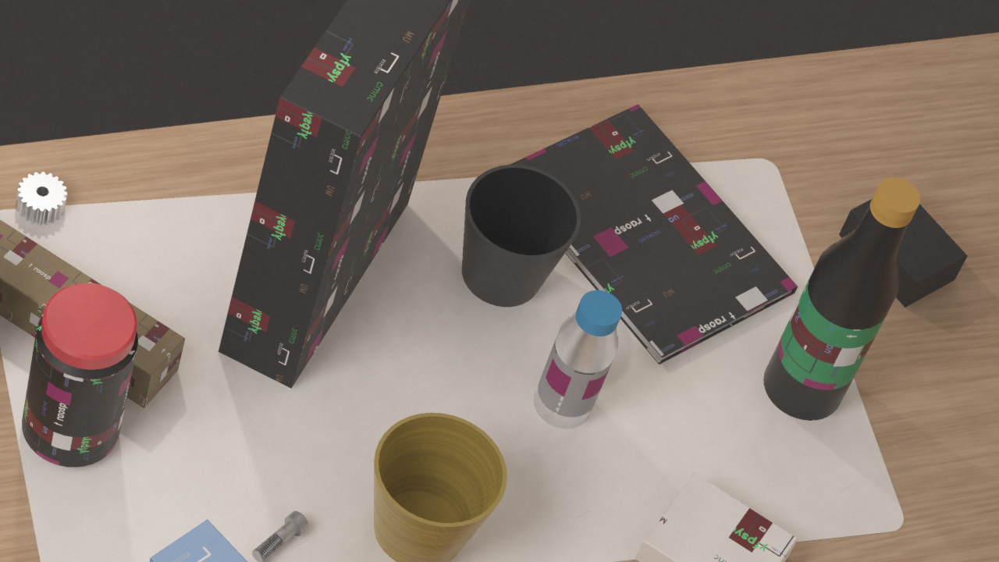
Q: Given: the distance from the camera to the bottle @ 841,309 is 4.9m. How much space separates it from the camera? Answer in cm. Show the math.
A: Distance from the camera ≈ 490.0 cm (your figure)
Answer: 490.0 cm
